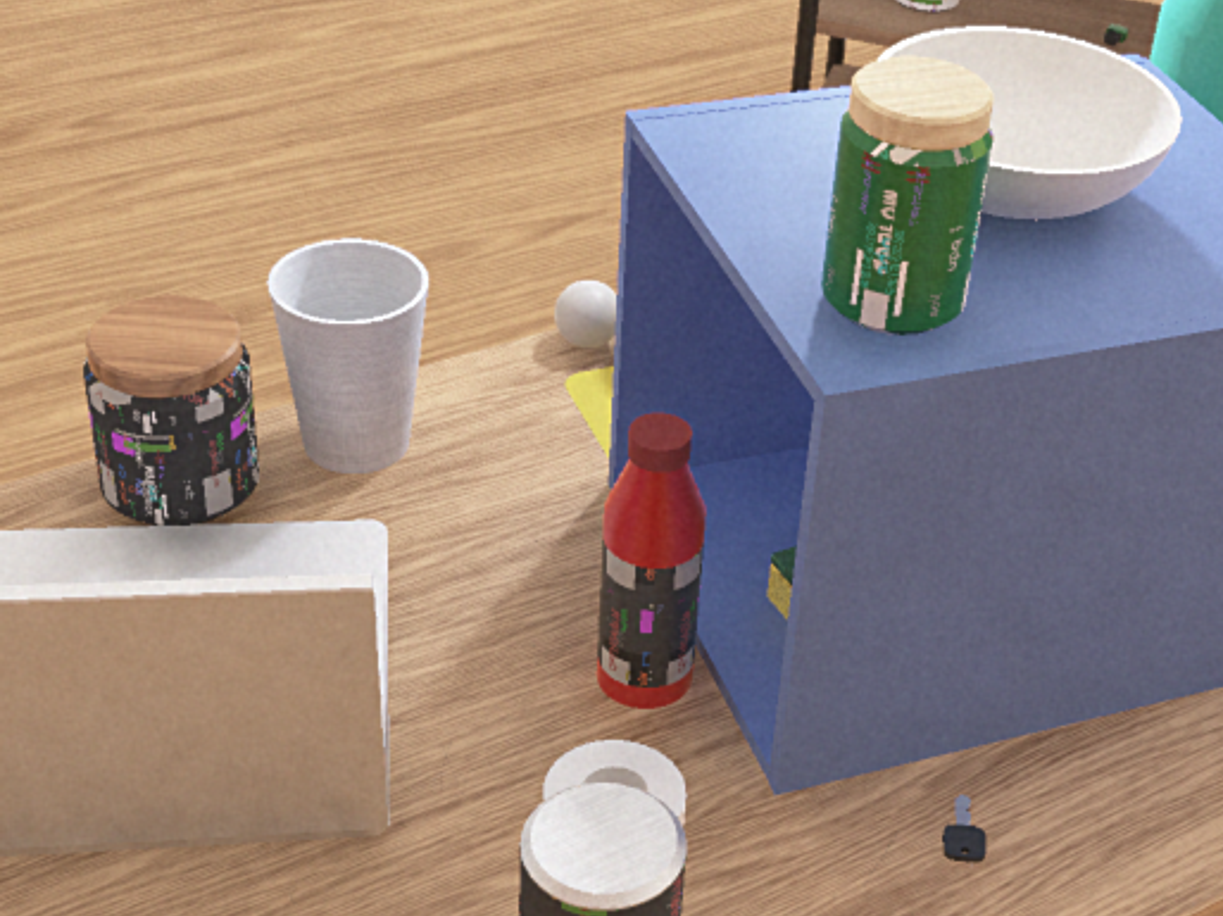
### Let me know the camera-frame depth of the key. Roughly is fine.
About 97 centimetres.

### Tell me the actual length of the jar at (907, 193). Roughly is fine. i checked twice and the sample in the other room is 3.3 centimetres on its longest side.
12 centimetres.

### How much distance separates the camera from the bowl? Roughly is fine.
Looks like 103 centimetres.

